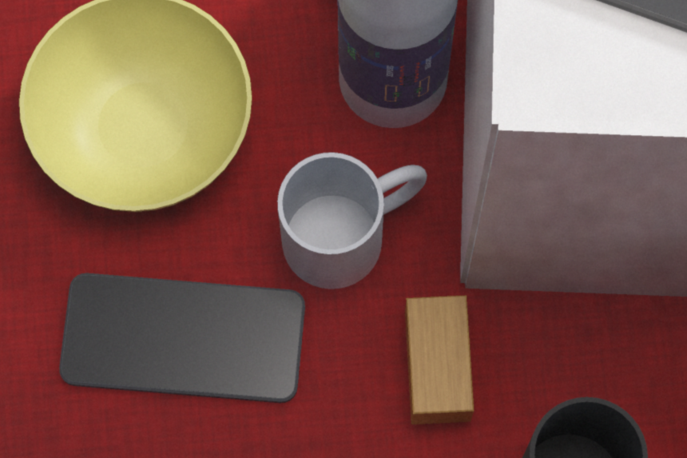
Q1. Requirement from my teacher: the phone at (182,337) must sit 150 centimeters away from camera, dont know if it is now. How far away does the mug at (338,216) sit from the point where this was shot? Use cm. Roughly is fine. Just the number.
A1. 140

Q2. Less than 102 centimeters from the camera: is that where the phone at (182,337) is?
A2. Nope.

